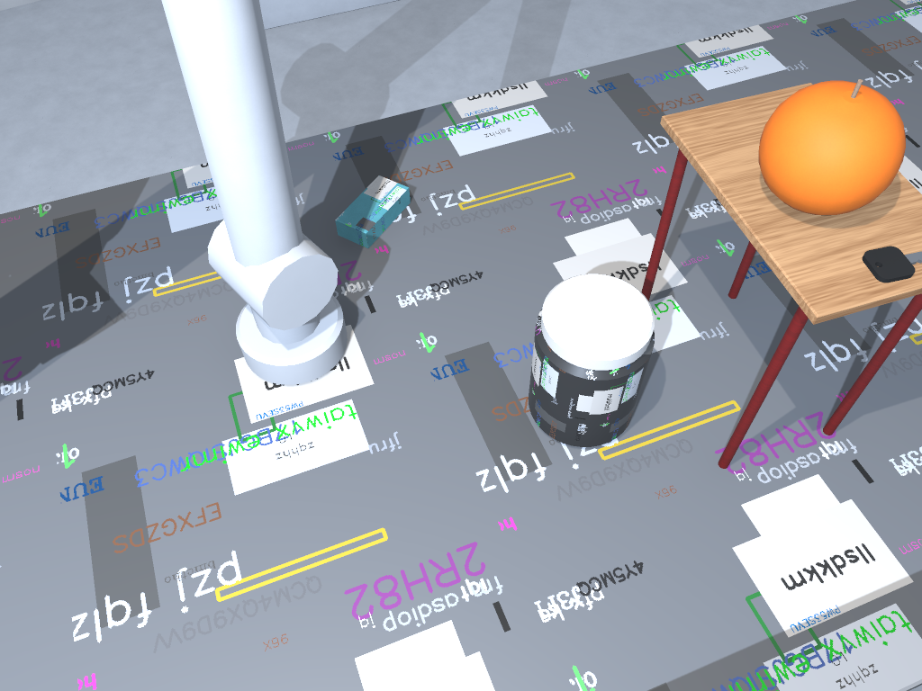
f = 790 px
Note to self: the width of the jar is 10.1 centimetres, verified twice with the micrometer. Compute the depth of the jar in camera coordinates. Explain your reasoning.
True span ≈ 10.1 cm, as given
Edges: (534, 343), (643, 376)
Apparent span = √((643 - 534)² + (376 - 343)²) = 114 px
Distance = focal length × true span / apparent span = 790 × 10.1 / 114 = 70.0 cm
